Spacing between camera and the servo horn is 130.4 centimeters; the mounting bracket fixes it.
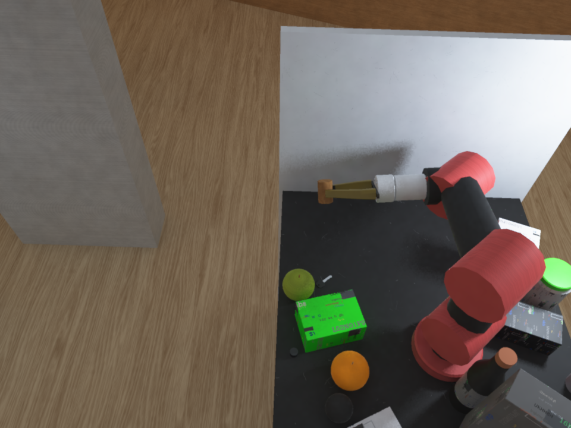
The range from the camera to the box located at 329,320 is 98.9 centimeters.
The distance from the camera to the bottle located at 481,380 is 83 centimeters.
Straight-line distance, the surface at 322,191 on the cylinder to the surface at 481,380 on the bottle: 49 centimeters.
